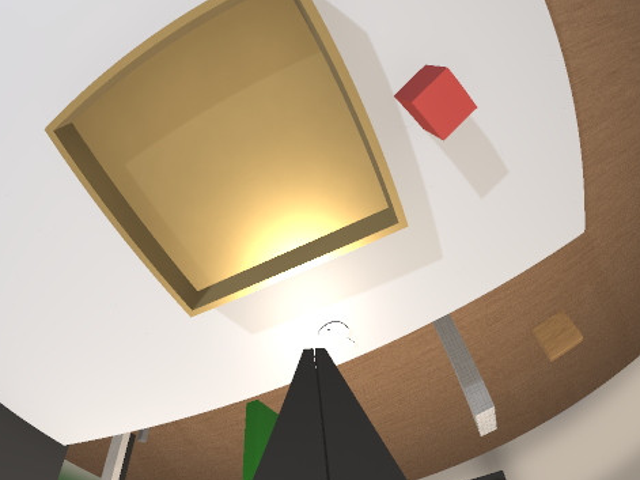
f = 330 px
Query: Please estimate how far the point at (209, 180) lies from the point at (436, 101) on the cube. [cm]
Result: Around 16 cm.
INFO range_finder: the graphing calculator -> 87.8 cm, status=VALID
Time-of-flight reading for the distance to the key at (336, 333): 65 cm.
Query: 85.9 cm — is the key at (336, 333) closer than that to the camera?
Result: yes
